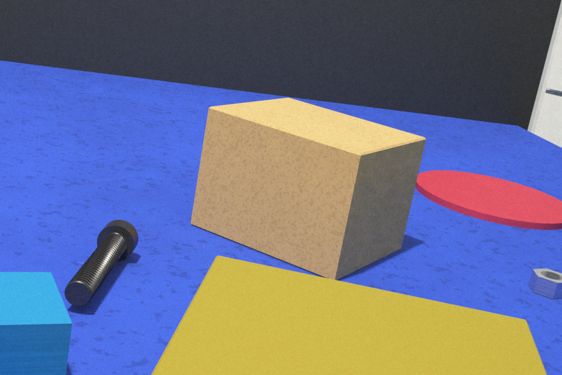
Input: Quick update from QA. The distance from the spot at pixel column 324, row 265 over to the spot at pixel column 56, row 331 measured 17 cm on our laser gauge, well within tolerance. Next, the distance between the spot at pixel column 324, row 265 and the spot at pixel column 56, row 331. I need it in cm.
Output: 17 cm
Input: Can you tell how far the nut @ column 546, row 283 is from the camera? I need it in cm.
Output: roughly 40.6 cm
